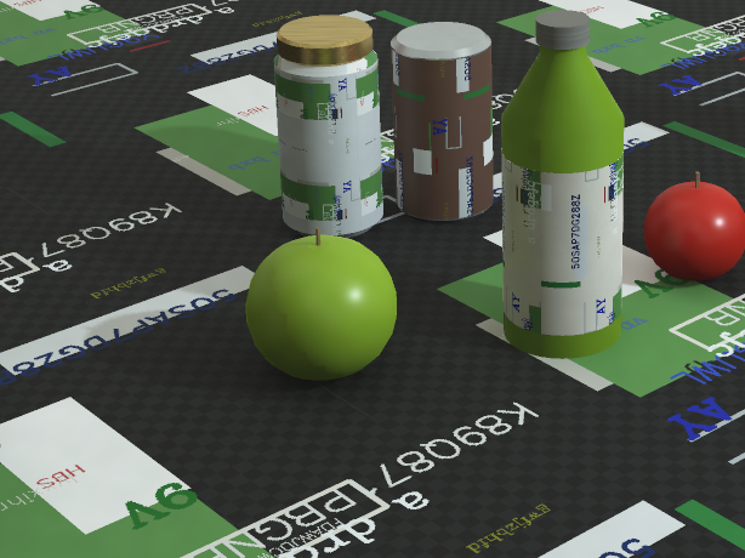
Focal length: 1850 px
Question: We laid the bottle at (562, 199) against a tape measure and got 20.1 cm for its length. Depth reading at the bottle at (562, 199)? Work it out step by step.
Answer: True size = 20.1 cm (as stated)
Opposite edges: (562, 10), (562, 358)
Size in pixels = 358 - 10 = 348 px
Distance from the camera = focal length * true size / size in pixels = 1850 * 20.1 / 348 = 106.9 cm
